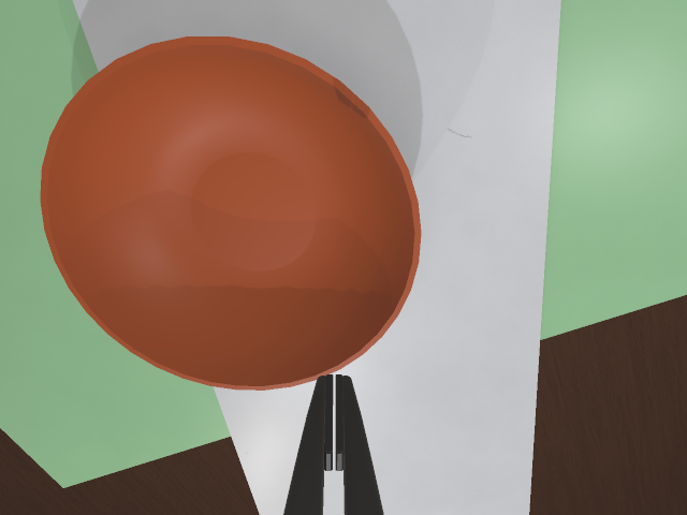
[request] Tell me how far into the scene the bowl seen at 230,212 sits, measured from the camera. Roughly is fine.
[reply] Around 23 centimeters
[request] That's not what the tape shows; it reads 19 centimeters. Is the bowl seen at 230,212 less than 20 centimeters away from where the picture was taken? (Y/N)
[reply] Y
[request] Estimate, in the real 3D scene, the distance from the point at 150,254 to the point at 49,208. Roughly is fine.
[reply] Around 5 centimeters
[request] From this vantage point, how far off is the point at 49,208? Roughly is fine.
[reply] Around 15 centimeters
